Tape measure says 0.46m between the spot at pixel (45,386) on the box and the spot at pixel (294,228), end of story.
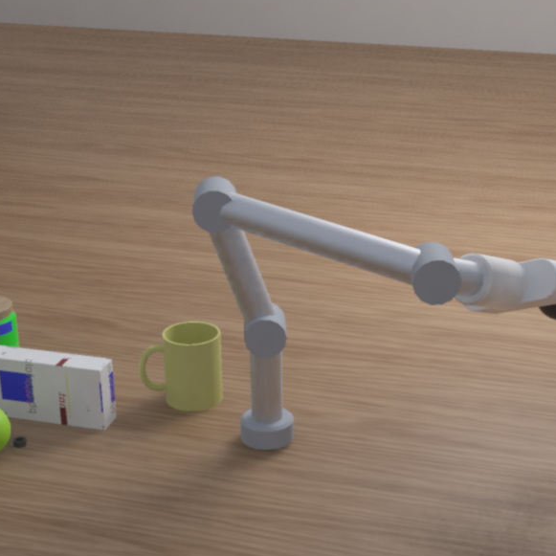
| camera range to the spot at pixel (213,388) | 1.72m |
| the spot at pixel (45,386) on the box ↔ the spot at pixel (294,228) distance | 0.46m |
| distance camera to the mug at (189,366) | 1.69m |
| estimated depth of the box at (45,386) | 1.67m |
